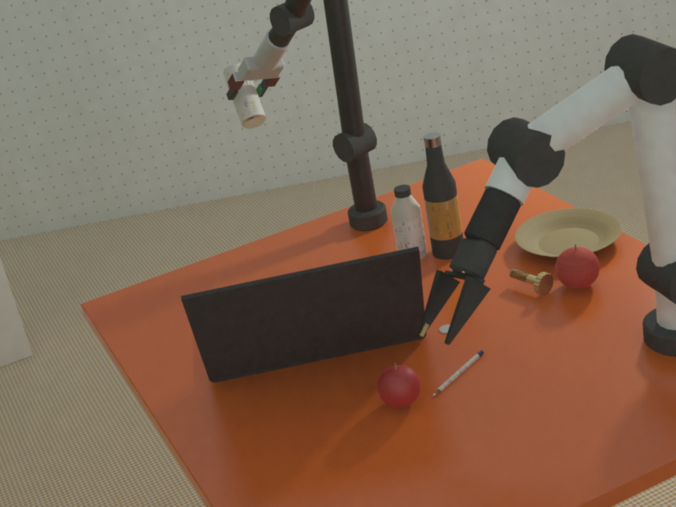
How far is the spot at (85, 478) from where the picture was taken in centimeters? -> around 319 centimeters
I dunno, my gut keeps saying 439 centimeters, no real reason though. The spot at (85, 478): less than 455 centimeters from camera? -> yes
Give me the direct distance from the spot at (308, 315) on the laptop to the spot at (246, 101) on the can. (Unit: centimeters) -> around 74 centimeters
